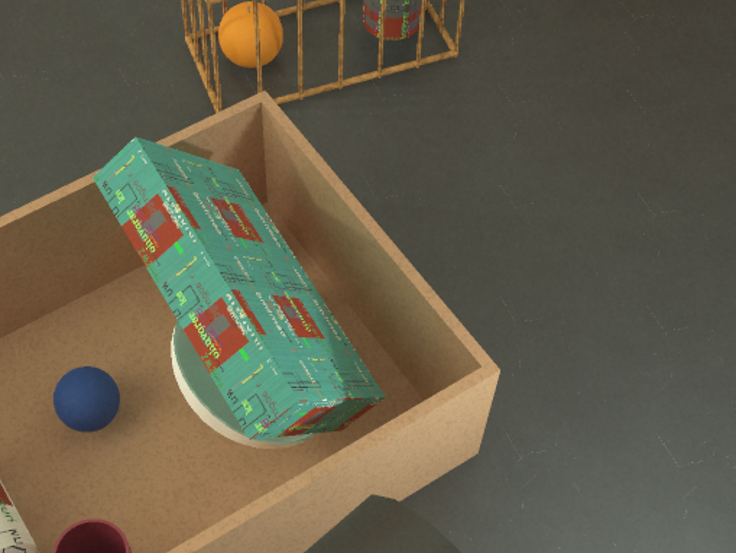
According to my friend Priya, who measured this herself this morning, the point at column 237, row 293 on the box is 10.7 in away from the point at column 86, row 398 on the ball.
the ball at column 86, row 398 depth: 50.3 in
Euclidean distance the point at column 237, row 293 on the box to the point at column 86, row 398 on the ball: 10.7 in
